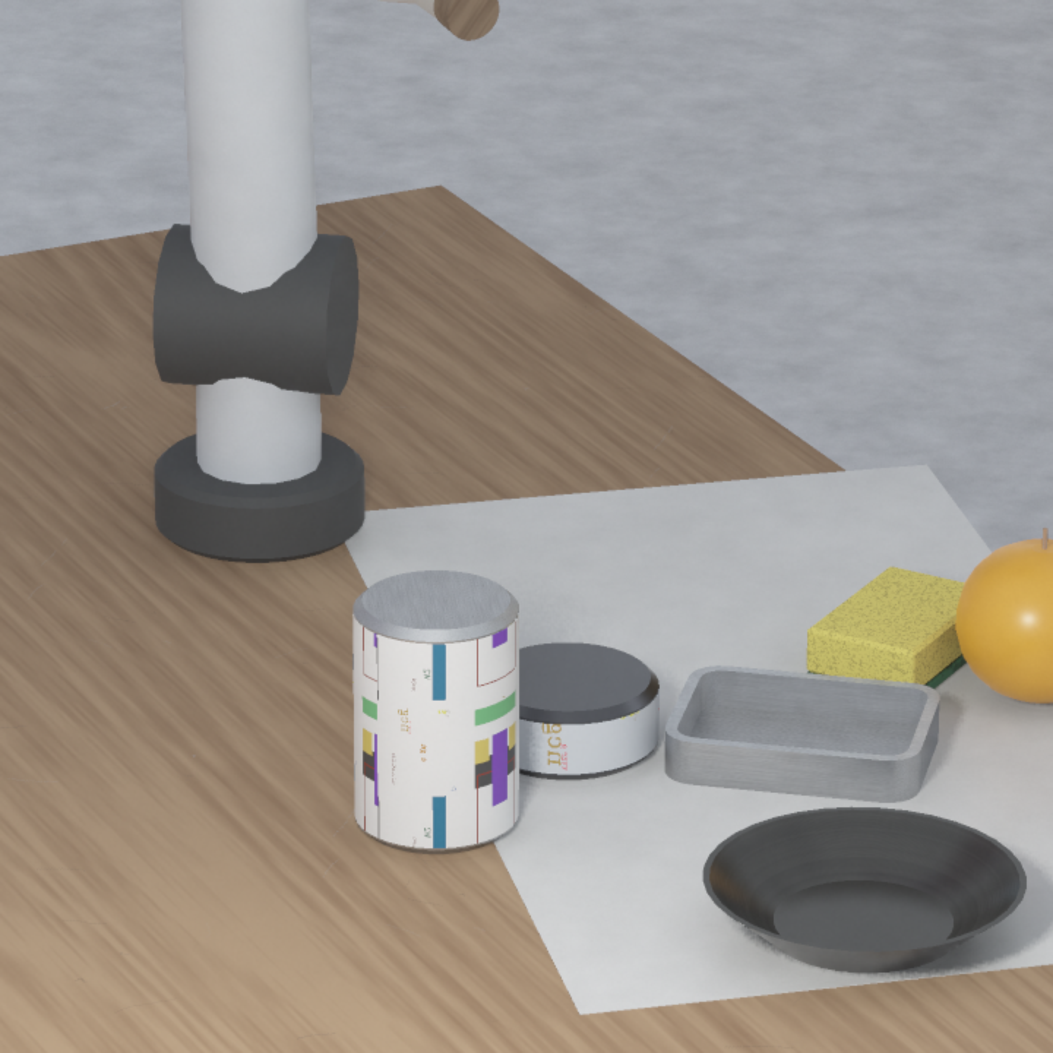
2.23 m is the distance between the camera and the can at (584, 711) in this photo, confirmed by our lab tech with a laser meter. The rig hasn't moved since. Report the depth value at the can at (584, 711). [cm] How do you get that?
Depth ≈ 223.0 cm (given)
Answer: 223.0 cm
